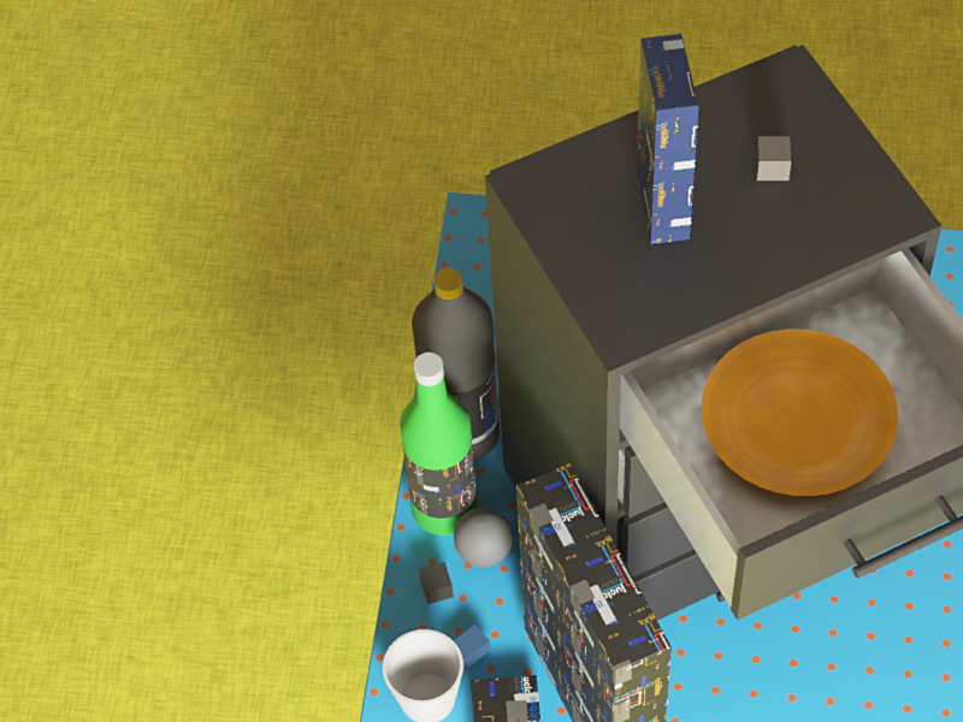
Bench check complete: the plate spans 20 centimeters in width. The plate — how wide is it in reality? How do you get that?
Physical size = 20.0 cm (given)
Answer: 20.0 cm
